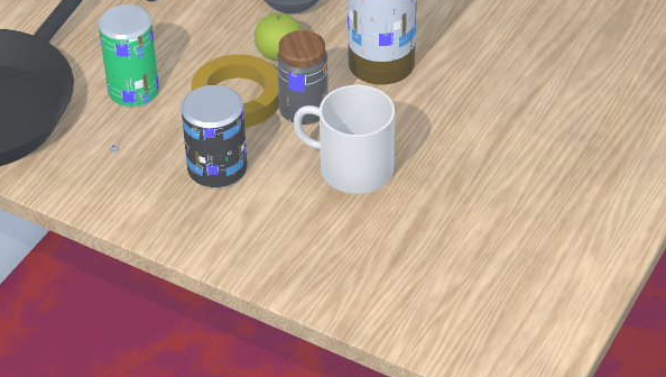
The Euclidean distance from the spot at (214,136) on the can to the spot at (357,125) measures 0.2 m.
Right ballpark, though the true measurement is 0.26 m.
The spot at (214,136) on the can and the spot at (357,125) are 0.26 m apart.
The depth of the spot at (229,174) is 2.76 m.
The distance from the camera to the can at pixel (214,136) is 2.69 m.
